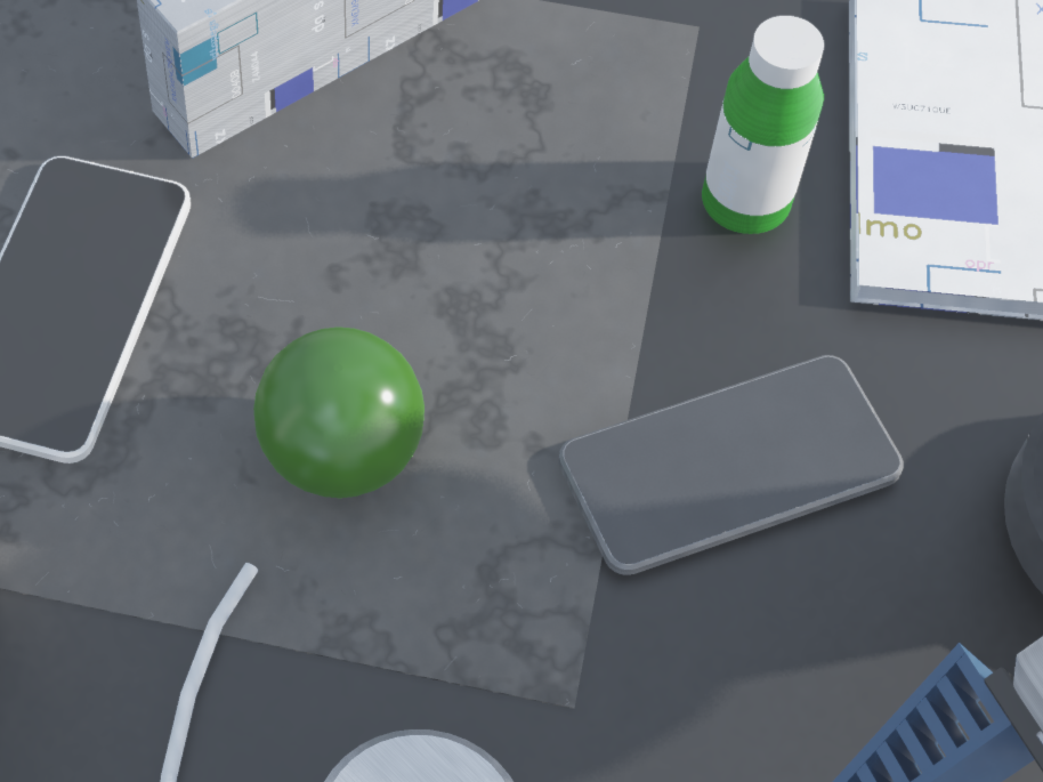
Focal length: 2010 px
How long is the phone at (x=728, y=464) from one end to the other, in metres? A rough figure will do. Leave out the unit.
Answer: 0.14
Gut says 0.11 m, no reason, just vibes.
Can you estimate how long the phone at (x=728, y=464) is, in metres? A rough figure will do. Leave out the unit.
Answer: 0.14
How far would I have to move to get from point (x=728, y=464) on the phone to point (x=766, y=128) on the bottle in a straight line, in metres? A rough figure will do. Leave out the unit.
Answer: 0.15
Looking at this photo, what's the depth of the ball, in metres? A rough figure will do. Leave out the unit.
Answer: 0.83
